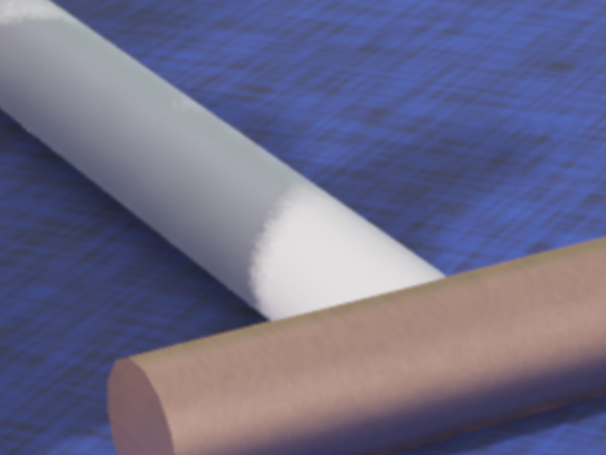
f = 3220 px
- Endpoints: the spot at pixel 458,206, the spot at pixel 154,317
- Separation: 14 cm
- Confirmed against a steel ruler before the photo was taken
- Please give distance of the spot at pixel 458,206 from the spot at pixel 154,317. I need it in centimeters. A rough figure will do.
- 14 cm
